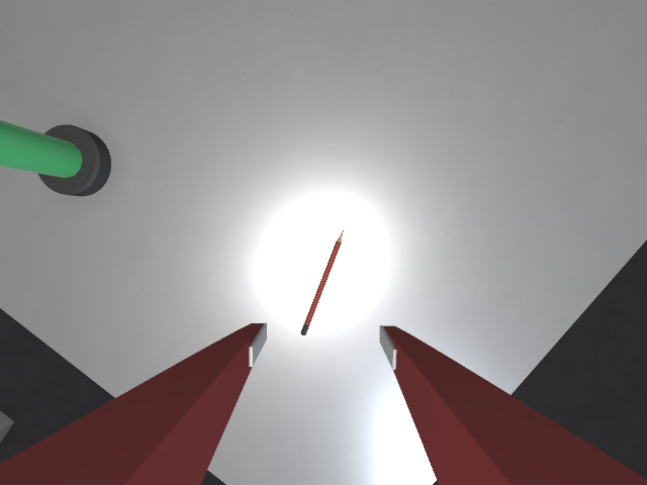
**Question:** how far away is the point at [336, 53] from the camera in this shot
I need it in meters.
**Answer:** I'd estimate 0.326 m.

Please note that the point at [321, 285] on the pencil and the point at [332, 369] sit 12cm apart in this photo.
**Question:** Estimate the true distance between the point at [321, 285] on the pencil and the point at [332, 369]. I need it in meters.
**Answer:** The answer is 0.12 m.

